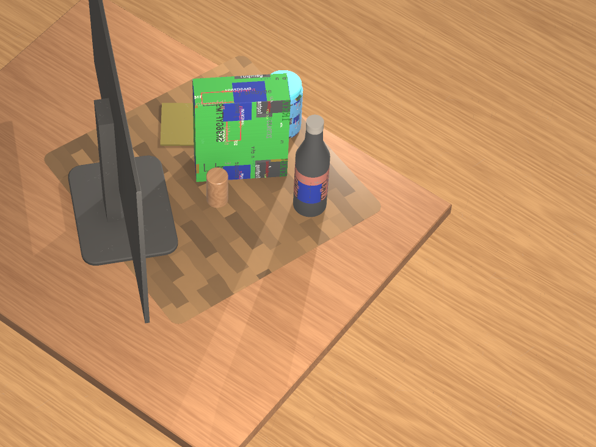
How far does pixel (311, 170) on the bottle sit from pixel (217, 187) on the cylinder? 0.18m.
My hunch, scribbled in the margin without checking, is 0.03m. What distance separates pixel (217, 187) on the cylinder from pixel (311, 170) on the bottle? 0.18m.
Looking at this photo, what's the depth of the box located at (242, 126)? 3.07m.
